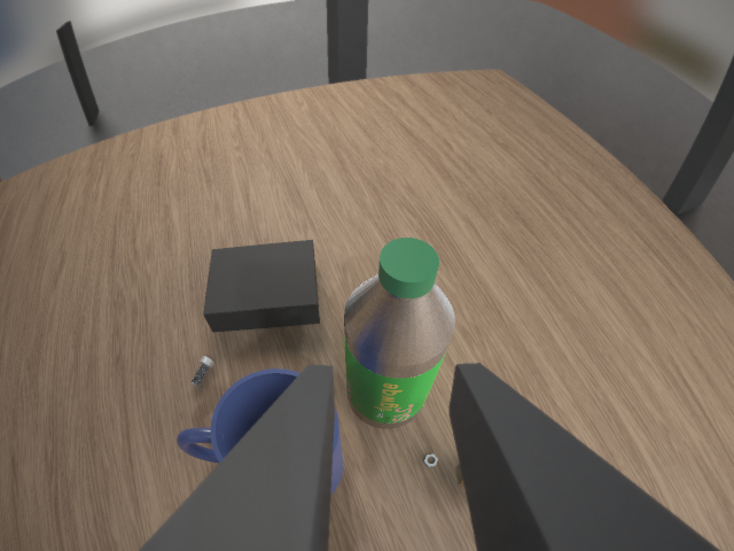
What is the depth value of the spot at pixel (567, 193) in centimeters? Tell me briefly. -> The spot at pixel (567, 193) has a depth from the camera of 51.2 cm.
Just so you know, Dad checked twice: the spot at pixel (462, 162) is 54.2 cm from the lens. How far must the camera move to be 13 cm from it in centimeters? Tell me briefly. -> It works out to 41.2 cm.
